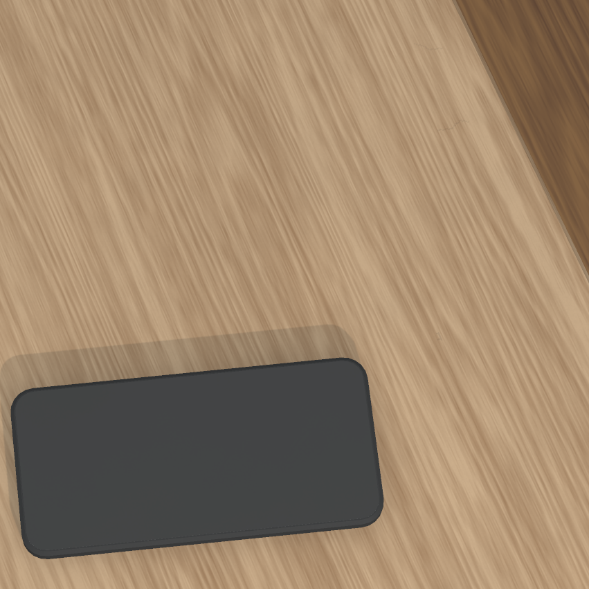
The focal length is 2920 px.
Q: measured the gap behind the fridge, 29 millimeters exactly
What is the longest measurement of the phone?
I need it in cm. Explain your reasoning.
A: Distance from the camera ≈ 115.5 cm
Edges: (16, 476), (375, 440)
Apparent span = √((375 − 16)² + (476 − 440)²) = 361 px
Actual span = distance from the camera × apparent span / focal length = 115.5 × 361 / 2920 = 14.3 cm
